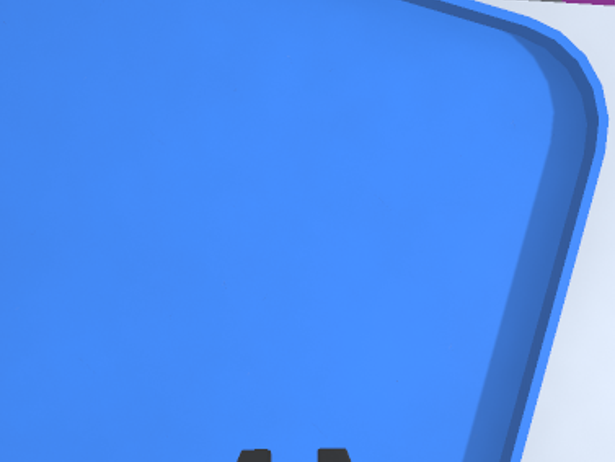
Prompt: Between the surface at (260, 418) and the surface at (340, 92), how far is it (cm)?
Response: approx. 12 cm

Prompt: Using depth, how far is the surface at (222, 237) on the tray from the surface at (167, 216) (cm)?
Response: approx. 2.1 cm

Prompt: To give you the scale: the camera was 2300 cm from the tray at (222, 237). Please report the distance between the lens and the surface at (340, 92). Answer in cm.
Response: approx. 20.3 cm

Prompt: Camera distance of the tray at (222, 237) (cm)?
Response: I think there's been a mix-up: it looks like 20.2 cm, not 2300 cm.

